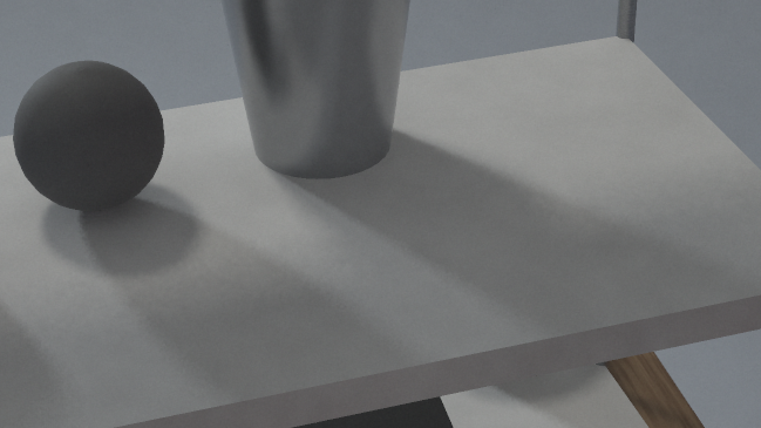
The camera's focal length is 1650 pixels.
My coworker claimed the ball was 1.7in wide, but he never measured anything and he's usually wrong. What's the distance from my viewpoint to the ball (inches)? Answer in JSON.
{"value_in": 23.5}
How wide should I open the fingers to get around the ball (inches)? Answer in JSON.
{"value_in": 2.2}
